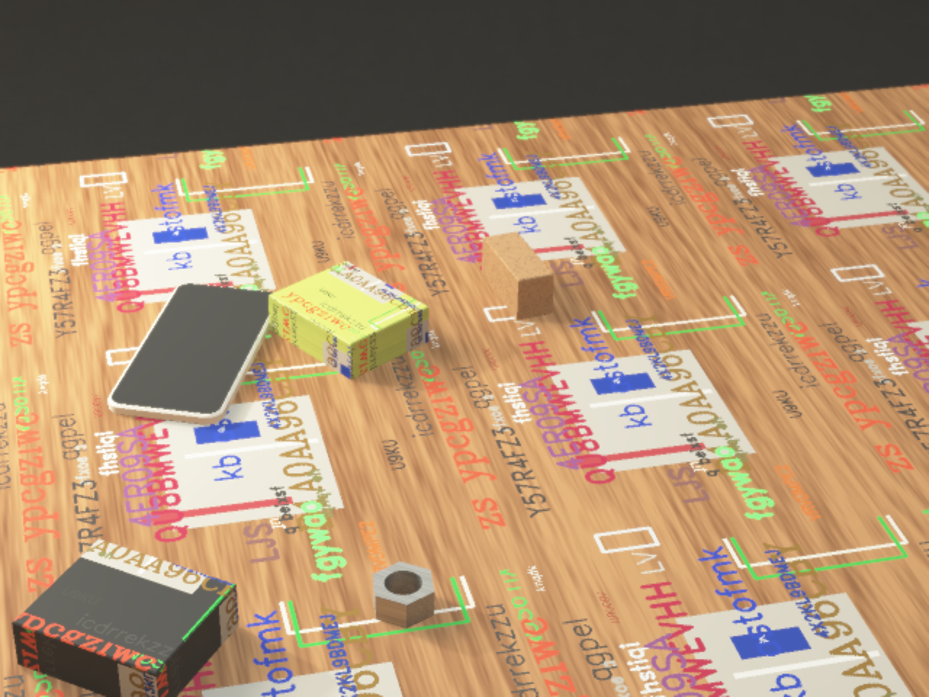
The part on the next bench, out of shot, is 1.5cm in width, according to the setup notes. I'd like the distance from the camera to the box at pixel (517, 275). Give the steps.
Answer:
Actual size ≈ 4.1 cm
Edge pixels: (495, 292), (539, 257)
Apparent size = √((539 − 495)² + (292 − 257)²) = 56 px
Focal length ≈ 1860 px
Distance = focal length × actual size / apparent size = 1860 × 4.1 / 56 = 136.2 cm
